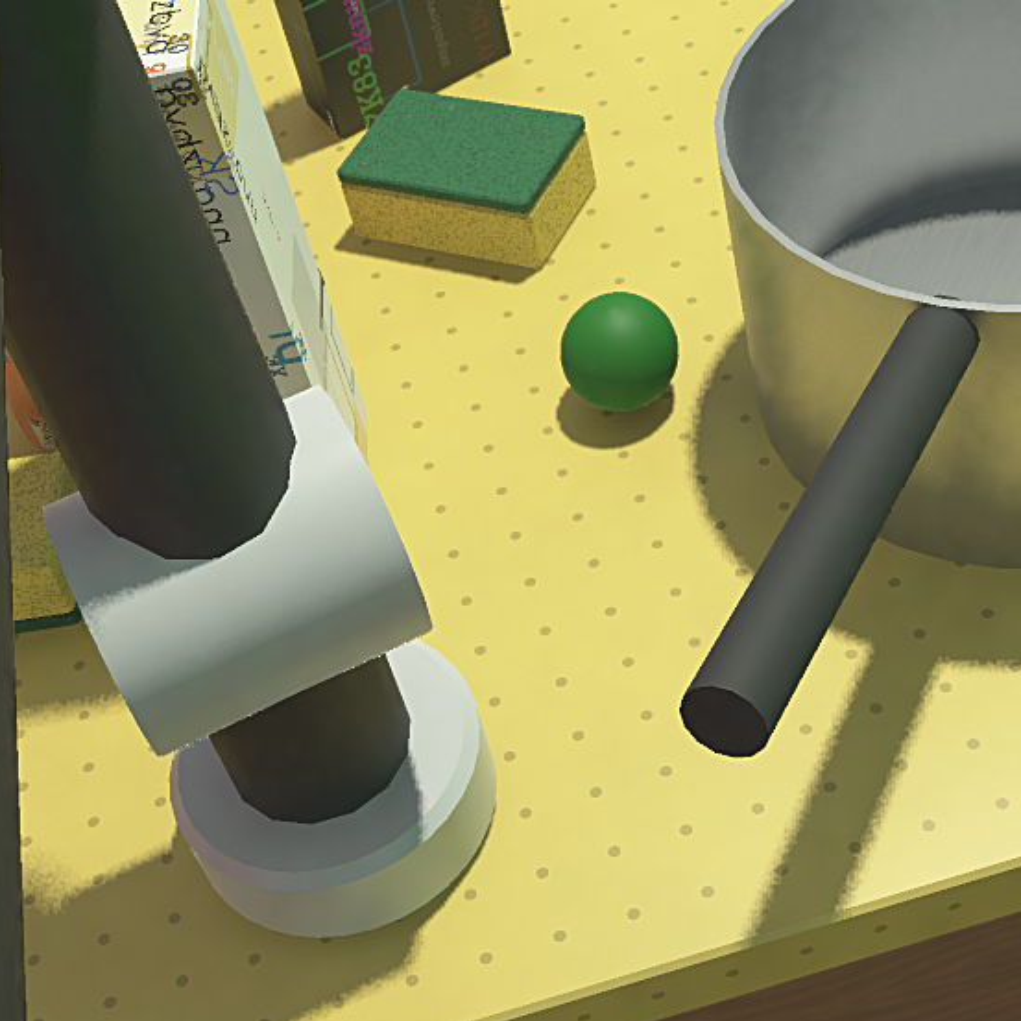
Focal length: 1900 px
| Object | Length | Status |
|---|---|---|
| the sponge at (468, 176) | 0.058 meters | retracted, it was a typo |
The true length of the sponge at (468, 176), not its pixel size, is 0.098 meters.
